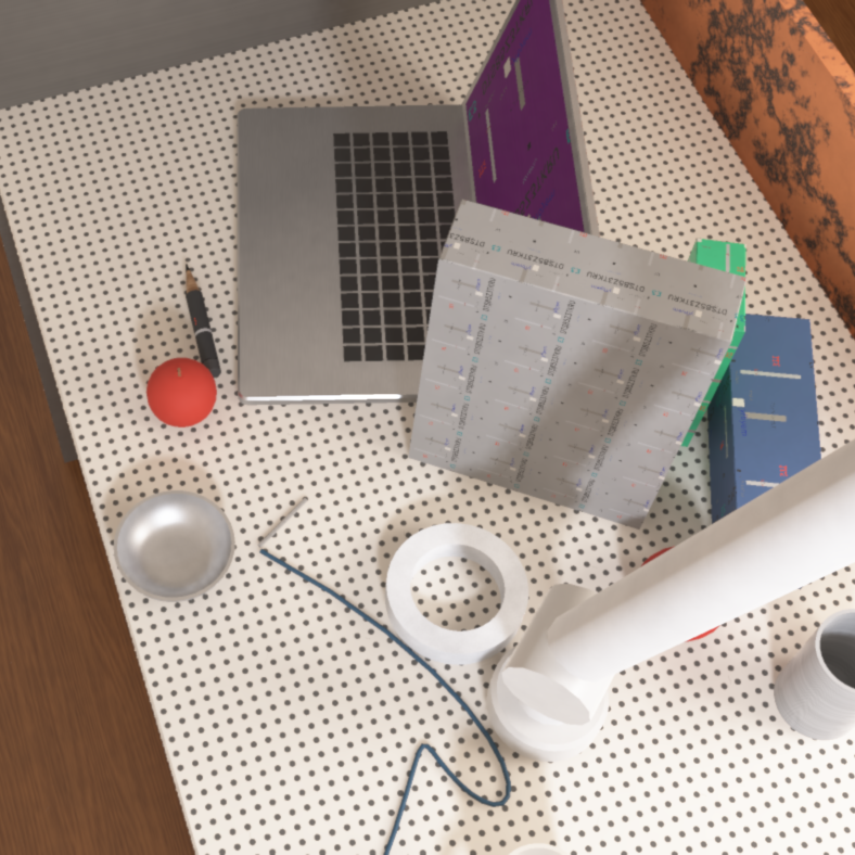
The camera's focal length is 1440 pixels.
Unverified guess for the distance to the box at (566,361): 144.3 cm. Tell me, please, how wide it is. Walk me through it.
Depth ≈ 104.6 cm
Endpoints: (428, 330), (700, 405)
Span in the image = √((700 - 428)² + (405 - 330)²) = 282 px
Physical span = depth · span in the image / focal length = 104.6 · 282 / 1440 = 20.5 cm
